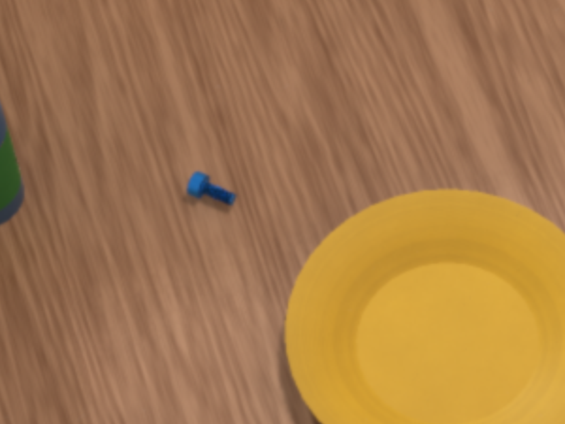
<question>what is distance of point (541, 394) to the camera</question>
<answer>1.35 metres</answer>
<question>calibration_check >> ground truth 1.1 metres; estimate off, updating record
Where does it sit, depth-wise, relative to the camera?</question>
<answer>1.1 metres</answer>
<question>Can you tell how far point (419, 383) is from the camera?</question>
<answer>1.11 metres</answer>
